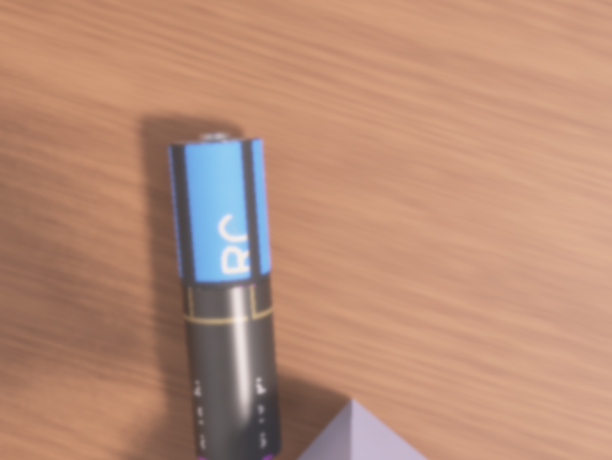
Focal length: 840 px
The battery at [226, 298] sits 16 cm from the camera.
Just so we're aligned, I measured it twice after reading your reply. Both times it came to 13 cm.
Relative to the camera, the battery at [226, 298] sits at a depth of 13 cm.
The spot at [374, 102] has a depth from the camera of 14 cm.
